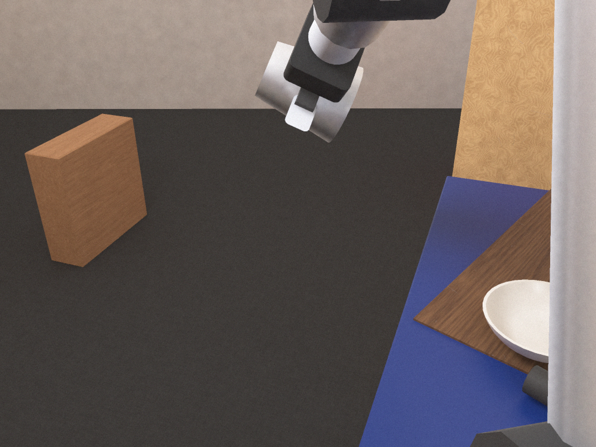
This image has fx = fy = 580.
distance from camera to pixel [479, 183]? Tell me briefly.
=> It's about 82.5 cm away.
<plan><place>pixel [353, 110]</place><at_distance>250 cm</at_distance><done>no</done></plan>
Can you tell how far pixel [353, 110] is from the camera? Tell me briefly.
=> Approximately 386.8 cm.
